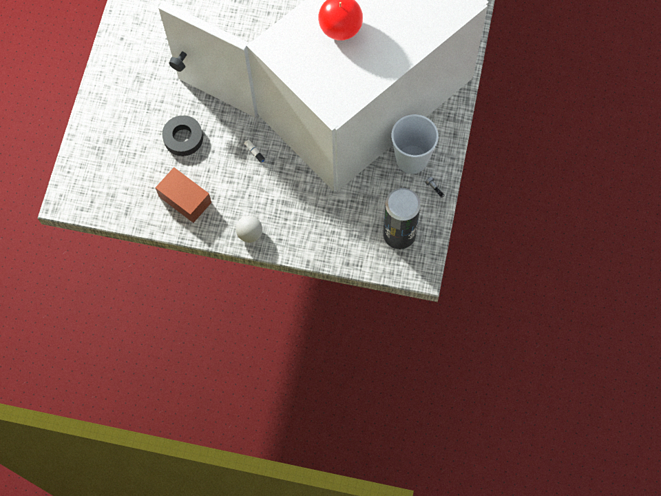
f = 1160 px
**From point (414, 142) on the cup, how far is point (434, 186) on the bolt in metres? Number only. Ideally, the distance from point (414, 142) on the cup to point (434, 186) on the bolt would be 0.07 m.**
0.08

